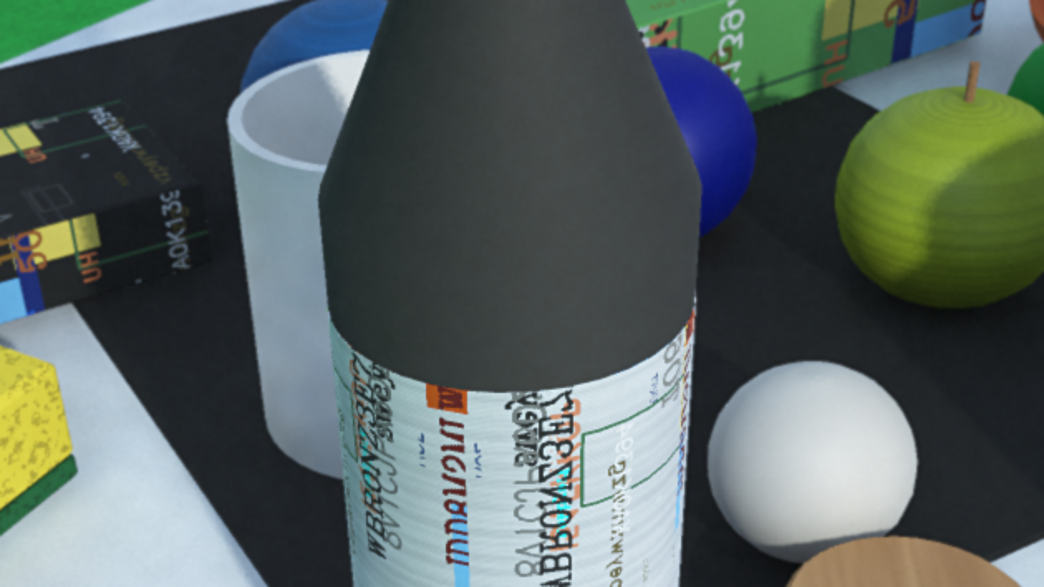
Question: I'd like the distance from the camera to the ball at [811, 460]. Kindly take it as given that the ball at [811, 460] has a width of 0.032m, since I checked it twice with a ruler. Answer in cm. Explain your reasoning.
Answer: Physical size = 3.2 cm (as stated)
Edges: (713, 490), (907, 425)
Apparent size = sqrt((907 - 713)^2 + (490 - 425)^2) = 205 px
Focal length: about 1570 px
Distance from the camera = focal length * physical size / apparent size = 1570 * 3.2 / 205 = 24.5 cm
